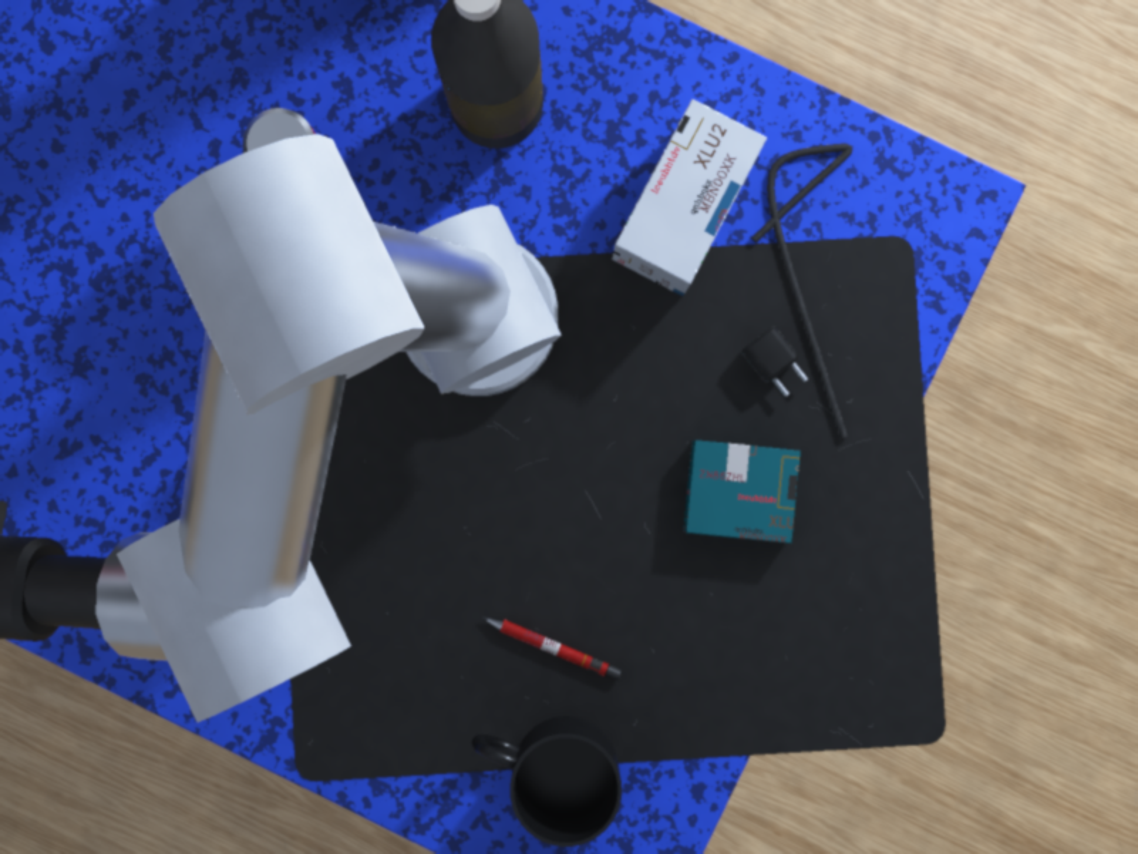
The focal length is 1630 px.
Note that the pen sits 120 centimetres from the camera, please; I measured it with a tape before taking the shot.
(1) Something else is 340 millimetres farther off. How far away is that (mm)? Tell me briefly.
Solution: It works out to 1540 millimetres.
